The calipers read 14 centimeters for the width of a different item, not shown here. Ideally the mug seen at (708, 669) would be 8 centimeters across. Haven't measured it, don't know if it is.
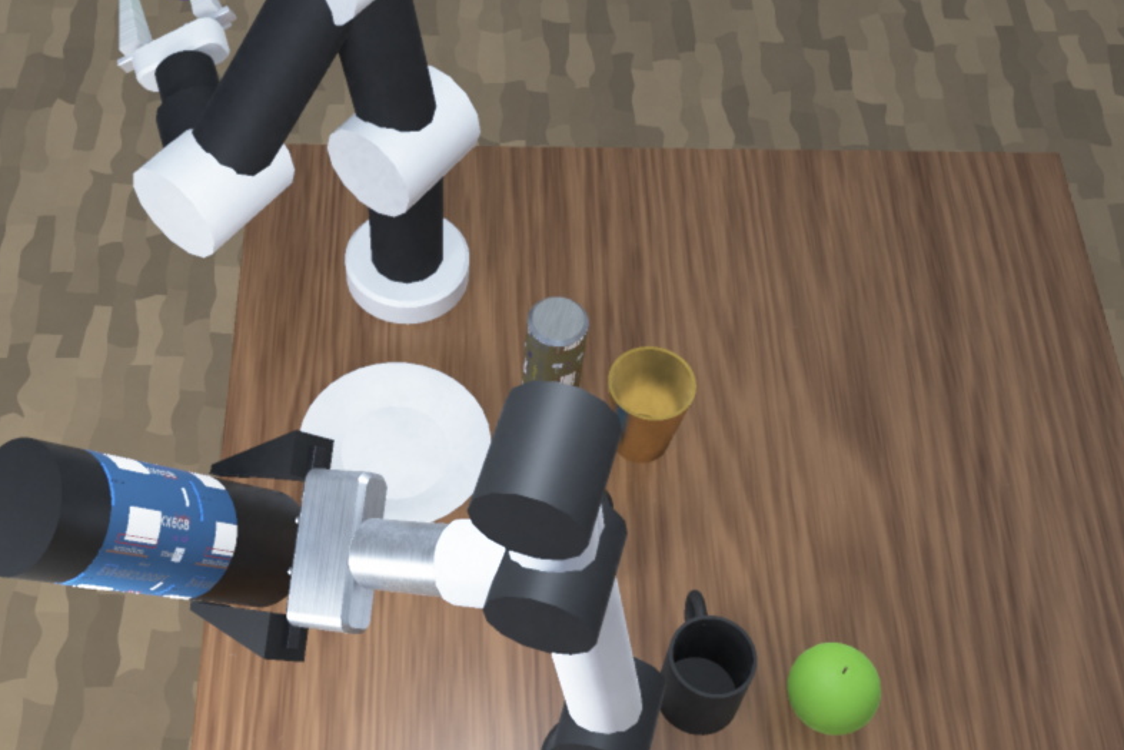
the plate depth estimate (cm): 137
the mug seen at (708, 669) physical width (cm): 7
